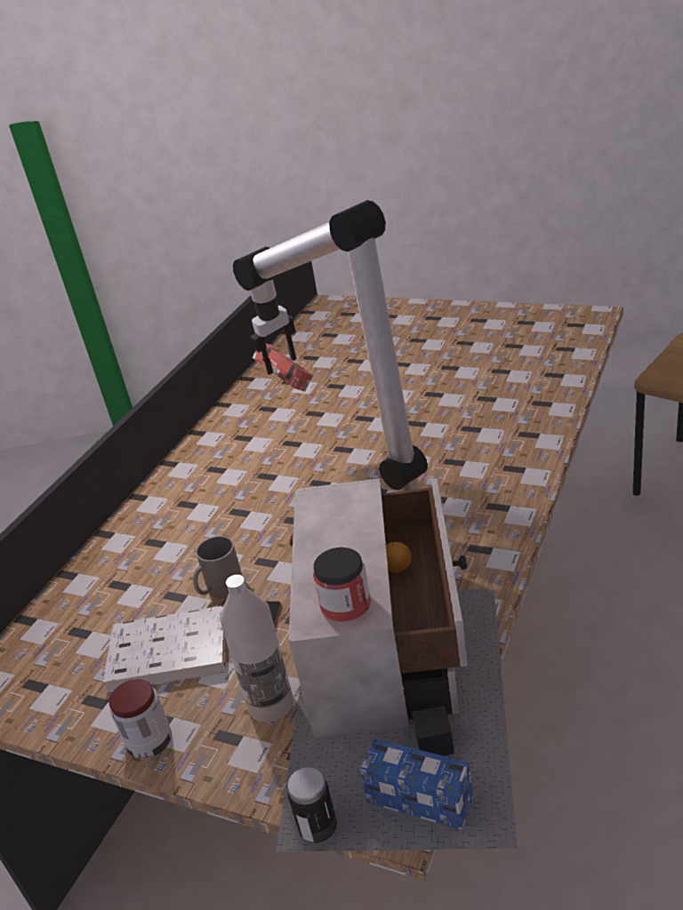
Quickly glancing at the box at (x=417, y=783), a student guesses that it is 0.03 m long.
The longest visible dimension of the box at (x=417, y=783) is 0.18 m.
